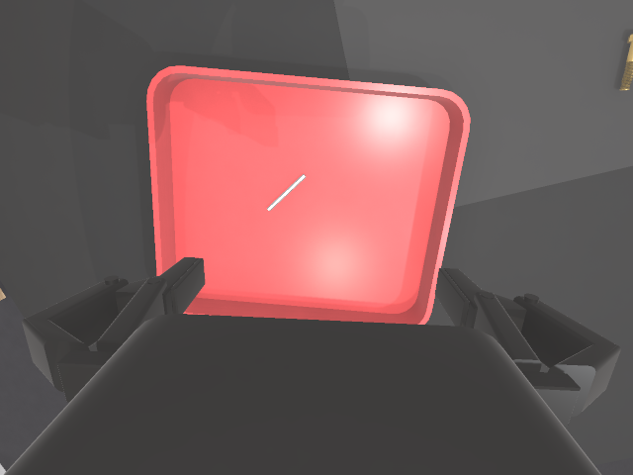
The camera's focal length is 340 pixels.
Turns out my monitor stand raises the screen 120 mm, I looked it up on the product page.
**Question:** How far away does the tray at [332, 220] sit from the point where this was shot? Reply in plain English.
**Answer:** I'd say 285 mm.

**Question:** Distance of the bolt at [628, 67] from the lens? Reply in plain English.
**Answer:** About 245 mm.

